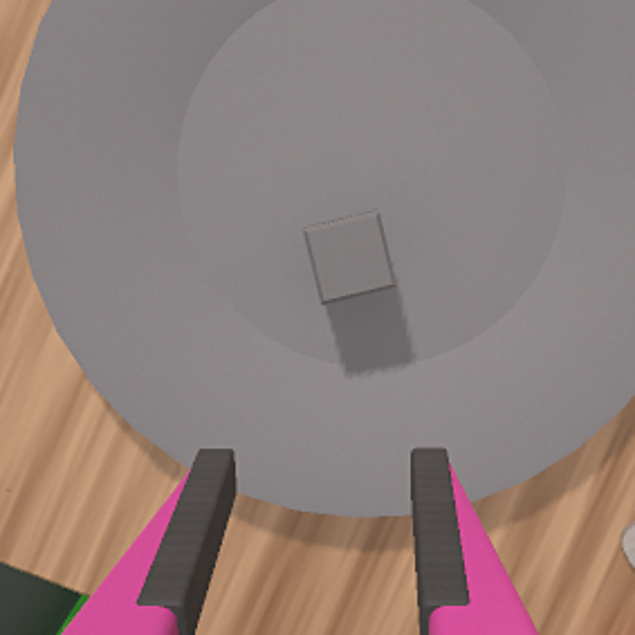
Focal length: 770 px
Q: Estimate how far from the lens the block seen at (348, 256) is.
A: 24 cm
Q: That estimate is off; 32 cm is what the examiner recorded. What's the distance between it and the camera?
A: 32 cm
